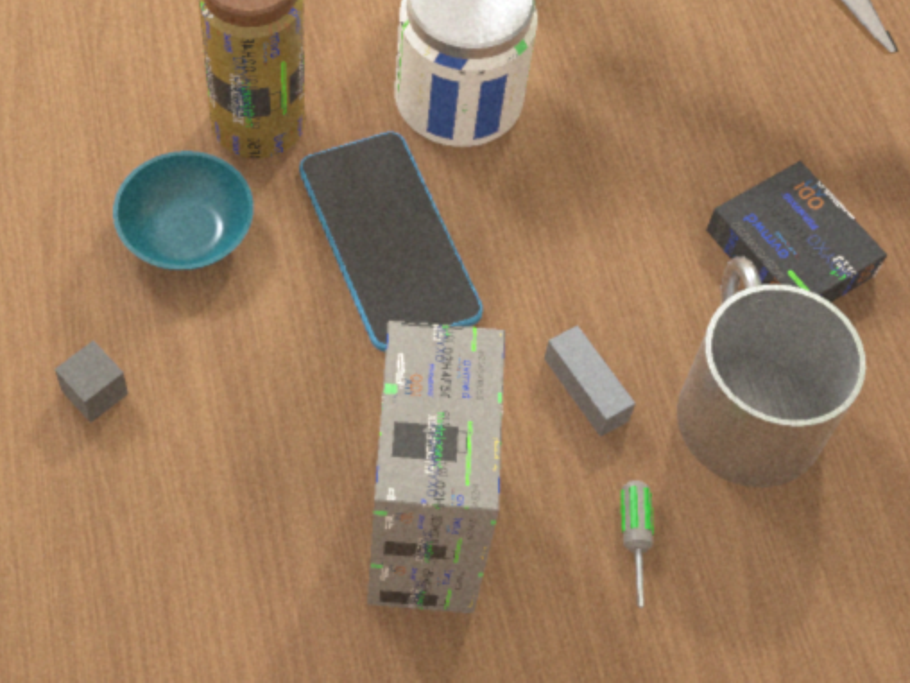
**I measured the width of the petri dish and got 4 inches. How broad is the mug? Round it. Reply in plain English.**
Width-wise, the mug comes in at 3 inches.

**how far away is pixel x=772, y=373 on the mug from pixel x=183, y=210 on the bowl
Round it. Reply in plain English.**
The distance from pixel x=183, y=210 on the bowl to pixel x=772, y=373 on the mug is 15 inches.

